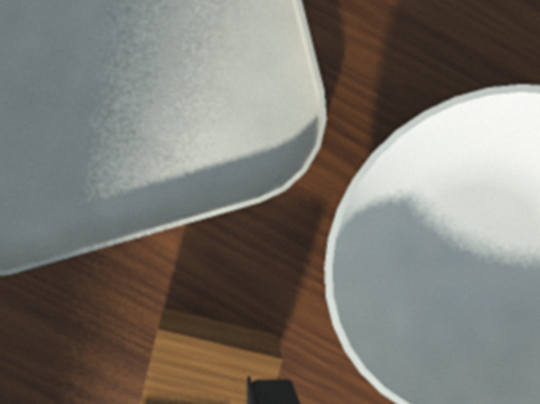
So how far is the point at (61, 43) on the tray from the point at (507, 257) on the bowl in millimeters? Around 223 millimetres, point to point.
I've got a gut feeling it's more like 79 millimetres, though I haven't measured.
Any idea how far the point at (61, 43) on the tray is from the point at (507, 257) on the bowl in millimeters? I'd say 223 millimetres.
